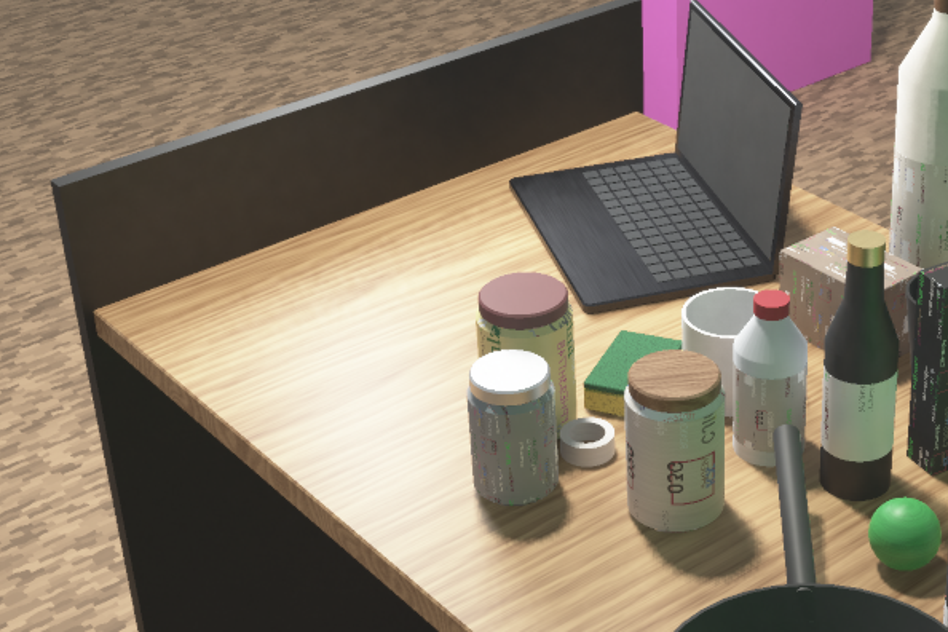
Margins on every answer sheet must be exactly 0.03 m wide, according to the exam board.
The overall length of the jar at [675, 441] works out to 0.15 m.
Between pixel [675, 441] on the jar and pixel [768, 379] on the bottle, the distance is 0.12 m.
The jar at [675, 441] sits 1.42 m from the camera.
